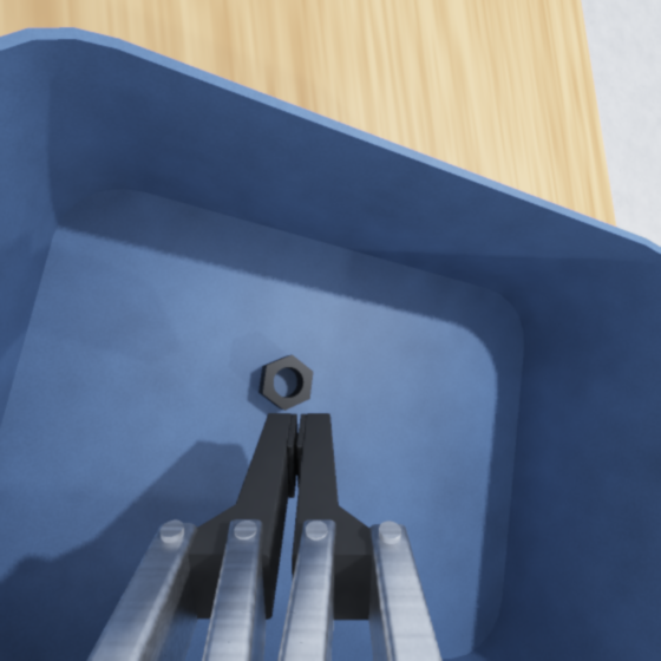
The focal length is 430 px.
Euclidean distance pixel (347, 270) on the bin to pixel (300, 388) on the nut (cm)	6
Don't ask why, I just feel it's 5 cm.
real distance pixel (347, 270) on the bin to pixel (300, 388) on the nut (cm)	6
